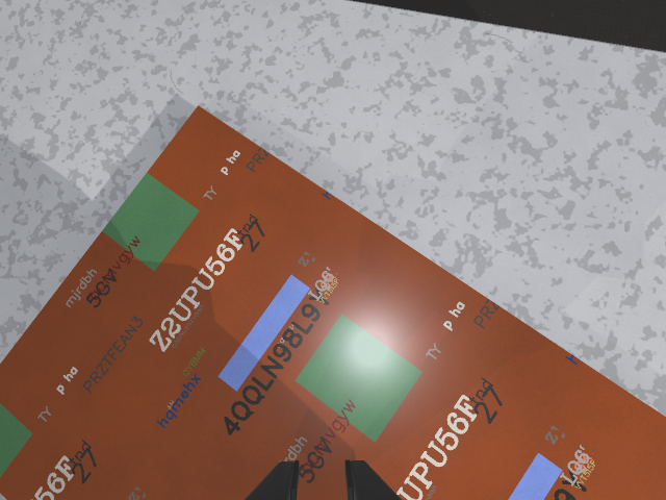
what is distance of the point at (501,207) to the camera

approximately 17.8 cm

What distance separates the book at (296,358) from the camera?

approximately 16.6 cm

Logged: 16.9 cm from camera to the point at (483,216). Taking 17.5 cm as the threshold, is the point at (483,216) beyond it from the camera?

no

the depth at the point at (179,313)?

approximately 16.5 cm

